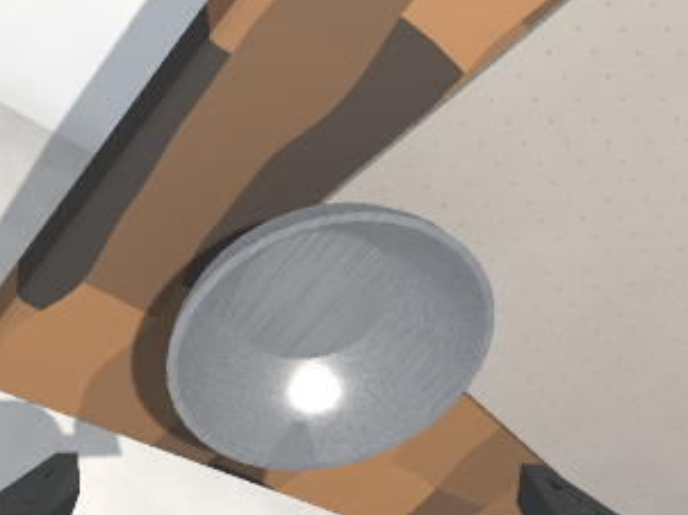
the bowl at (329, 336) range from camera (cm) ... 31
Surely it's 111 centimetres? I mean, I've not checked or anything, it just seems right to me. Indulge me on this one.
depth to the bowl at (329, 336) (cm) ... 31
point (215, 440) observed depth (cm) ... 28
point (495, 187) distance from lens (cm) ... 29
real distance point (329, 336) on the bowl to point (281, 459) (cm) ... 5
